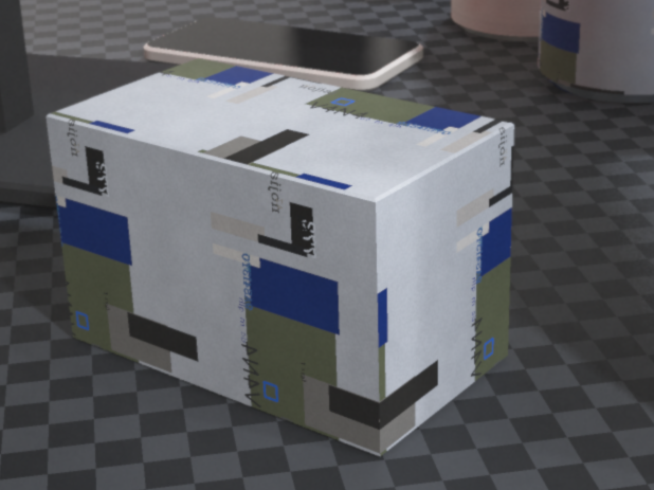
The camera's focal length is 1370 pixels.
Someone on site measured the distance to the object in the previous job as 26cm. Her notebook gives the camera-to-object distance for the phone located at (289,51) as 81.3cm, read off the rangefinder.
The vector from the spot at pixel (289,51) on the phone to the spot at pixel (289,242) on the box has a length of 40.4cm.
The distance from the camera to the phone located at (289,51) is 81.3cm.
